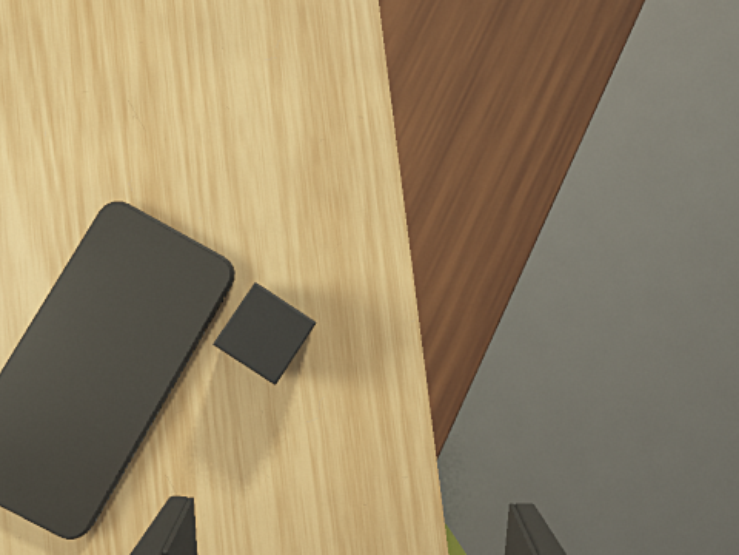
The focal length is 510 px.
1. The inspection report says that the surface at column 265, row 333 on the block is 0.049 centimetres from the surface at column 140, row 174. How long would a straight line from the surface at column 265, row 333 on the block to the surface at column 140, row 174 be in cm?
That 0.049 centimetres doesn't fit this picture. I'd estimate 11.3 centimetres.
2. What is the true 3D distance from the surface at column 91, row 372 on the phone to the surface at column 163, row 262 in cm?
6.5 centimetres
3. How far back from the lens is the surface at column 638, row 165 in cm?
103.8 centimetres
